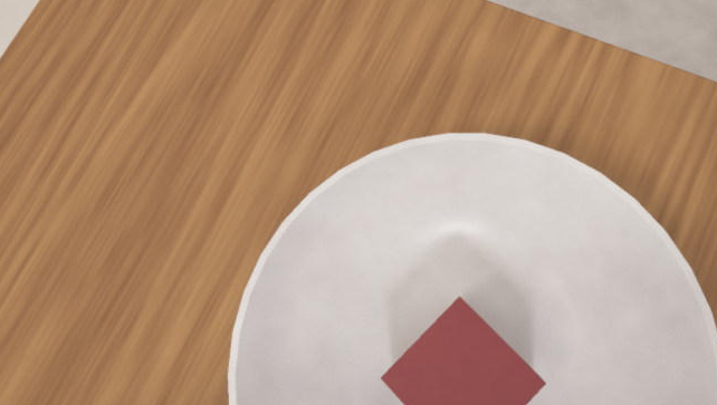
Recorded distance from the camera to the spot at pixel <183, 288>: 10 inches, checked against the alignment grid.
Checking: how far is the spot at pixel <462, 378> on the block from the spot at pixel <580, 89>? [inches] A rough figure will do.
6
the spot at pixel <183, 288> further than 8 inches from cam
Yep
